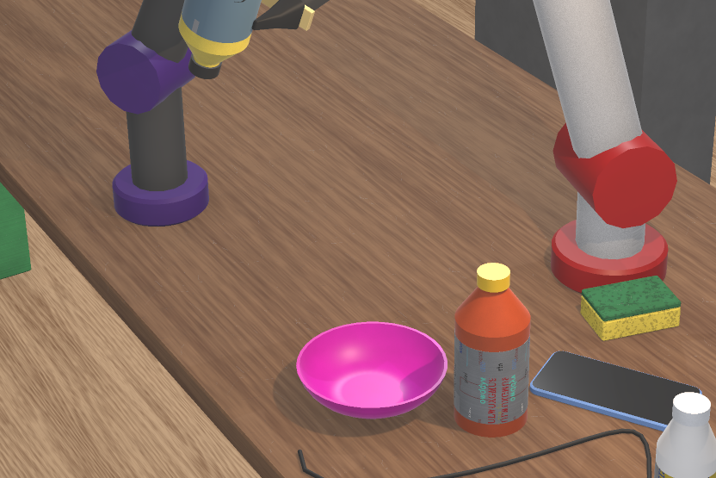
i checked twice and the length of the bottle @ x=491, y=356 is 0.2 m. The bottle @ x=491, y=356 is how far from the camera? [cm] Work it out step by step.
Real span ≈ 20.0 cm (your figure)
Edges: (491, 437), (493, 263)
Apparent span = √((493 - 491)² + (437 - 263)²) = 174 px
Focal length ≈ 1820 px
Depth = focal length × real span / apparent span = 1820 × 20.0 / 174 = 209.2 cm
